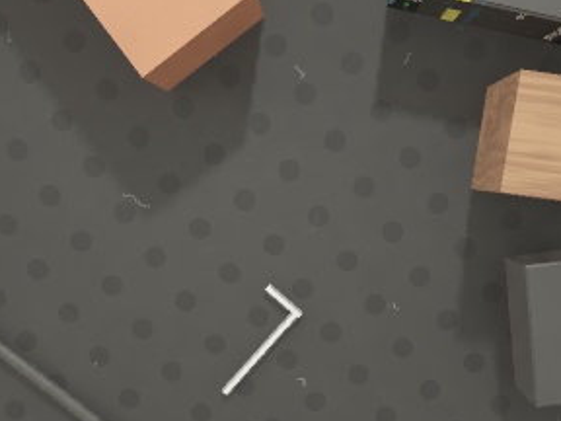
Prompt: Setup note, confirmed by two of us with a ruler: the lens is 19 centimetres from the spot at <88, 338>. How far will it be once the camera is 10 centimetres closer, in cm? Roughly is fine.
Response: That comes to 9 centimetres.

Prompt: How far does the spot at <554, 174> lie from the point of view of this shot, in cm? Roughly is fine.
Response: The camera is 15 centimetres from the spot at <554, 174>.

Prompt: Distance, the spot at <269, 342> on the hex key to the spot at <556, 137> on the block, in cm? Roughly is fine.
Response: 10 centimetres

